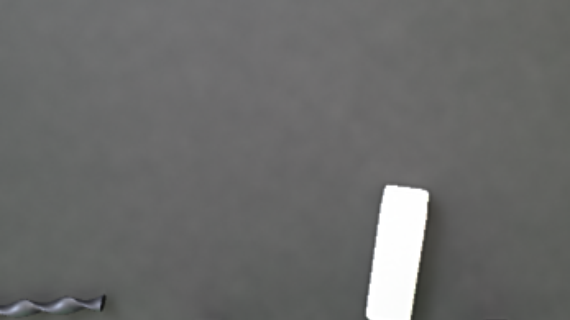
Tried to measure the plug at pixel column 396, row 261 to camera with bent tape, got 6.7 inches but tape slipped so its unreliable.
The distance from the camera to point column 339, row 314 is 6.5 inches.
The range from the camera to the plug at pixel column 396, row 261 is 5.9 inches.
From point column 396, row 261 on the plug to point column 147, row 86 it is 3.4 inches.
